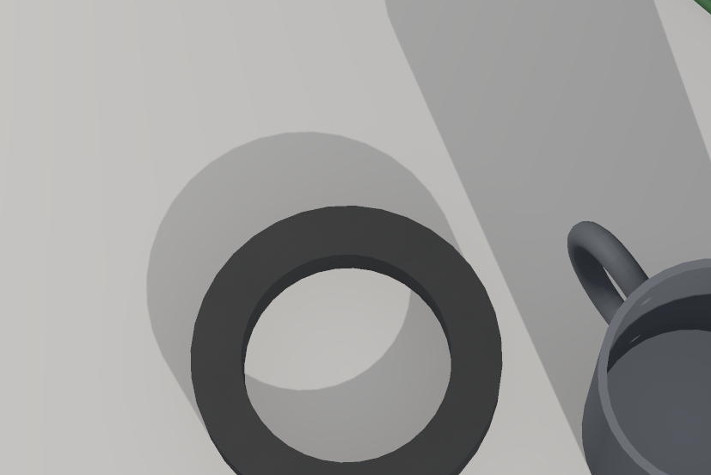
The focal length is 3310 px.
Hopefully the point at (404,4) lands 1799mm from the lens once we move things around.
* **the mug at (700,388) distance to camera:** 1208mm.
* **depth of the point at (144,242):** 1228mm.
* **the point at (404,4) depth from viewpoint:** 1245mm.
